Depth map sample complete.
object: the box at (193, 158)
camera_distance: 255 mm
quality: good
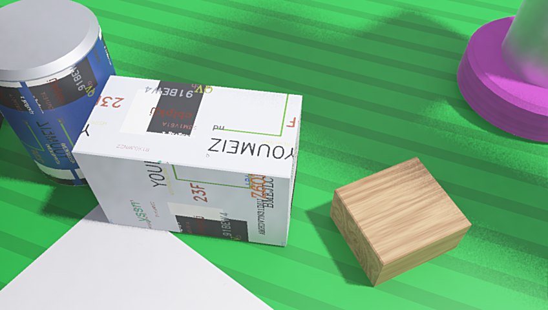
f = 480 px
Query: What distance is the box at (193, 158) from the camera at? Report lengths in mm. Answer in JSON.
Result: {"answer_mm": 255}
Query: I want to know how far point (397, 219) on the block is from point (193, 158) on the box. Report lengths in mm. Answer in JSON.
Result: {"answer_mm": 127}
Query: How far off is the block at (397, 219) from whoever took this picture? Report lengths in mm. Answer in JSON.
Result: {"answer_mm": 288}
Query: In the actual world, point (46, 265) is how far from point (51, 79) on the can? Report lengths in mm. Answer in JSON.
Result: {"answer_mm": 121}
